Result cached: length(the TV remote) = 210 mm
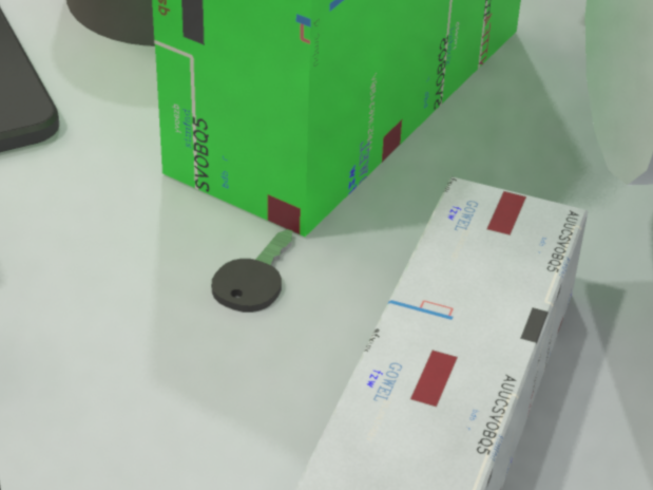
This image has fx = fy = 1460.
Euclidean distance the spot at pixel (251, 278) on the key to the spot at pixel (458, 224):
72 mm
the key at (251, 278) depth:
469 mm
